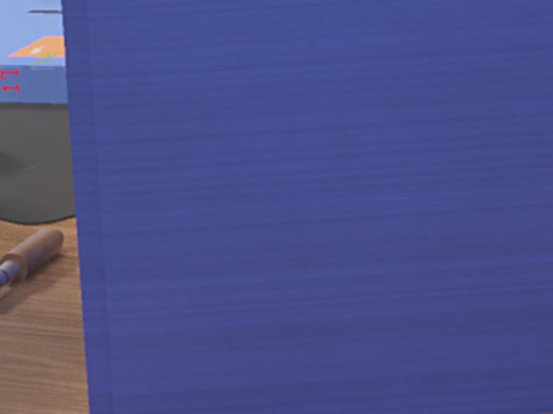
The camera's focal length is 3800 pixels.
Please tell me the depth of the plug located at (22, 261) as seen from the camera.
~1319 millimetres.
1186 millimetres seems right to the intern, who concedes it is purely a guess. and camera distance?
~1319 millimetres.
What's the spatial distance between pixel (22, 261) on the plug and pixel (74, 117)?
~214 millimetres.
